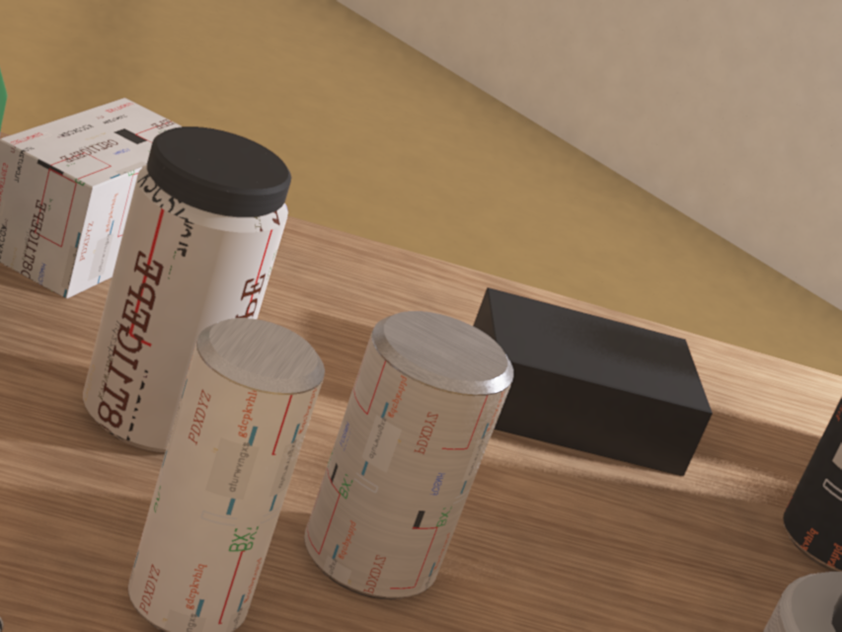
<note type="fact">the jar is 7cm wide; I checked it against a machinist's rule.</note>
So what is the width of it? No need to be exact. 7cm.
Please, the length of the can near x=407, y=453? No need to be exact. Approximately 13cm.
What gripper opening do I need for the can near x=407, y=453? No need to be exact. Approximately 6cm.
